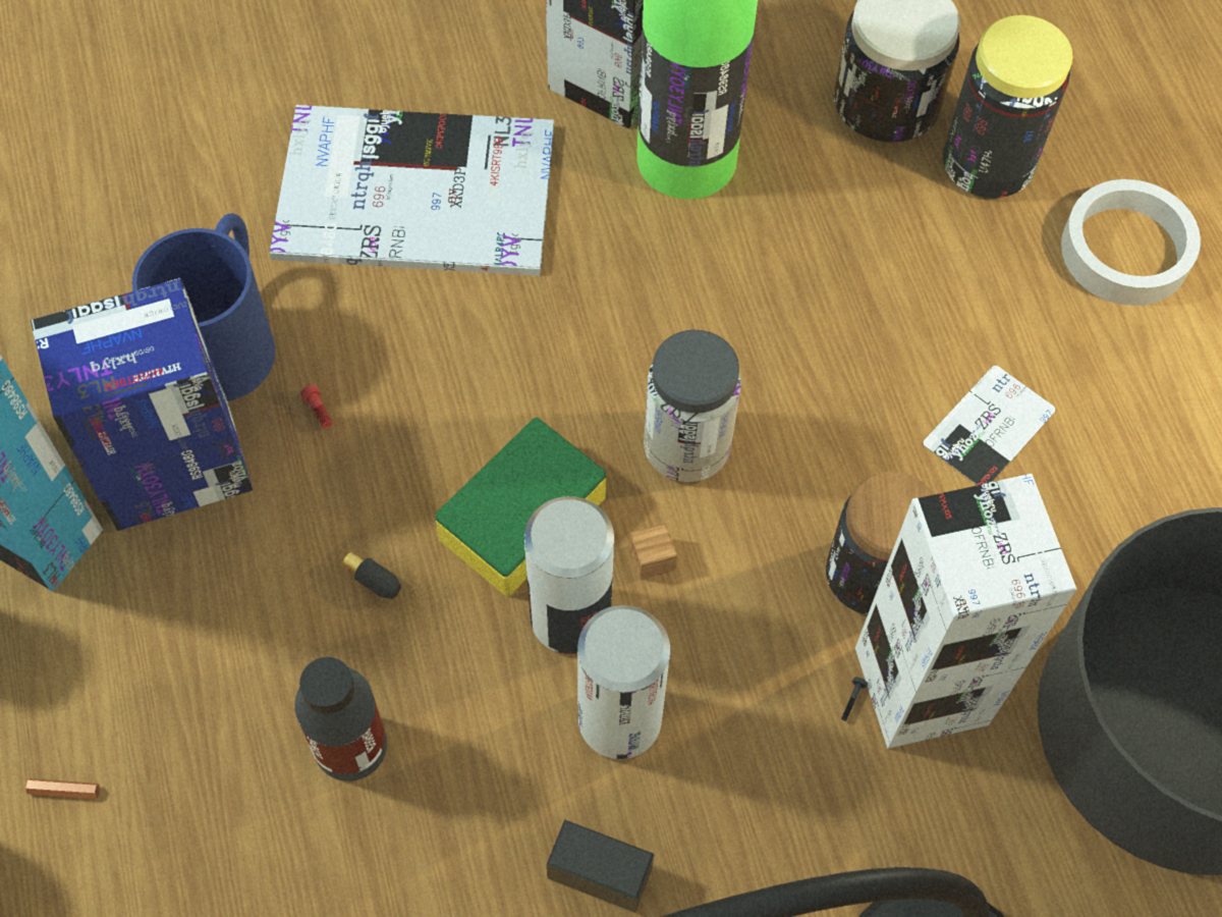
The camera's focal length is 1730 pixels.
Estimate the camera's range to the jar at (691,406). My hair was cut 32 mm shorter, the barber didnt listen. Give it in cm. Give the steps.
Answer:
True size ≈ 5.7 cm
Opposite edges: (647, 400), (736, 410)
Apparent size = √((736 - 647)² + (410 - 400)²) = 90 px
Distance from the camera = focal length · true size / apparent size = 1730 · 5.7 / 90 = 109.6 cm
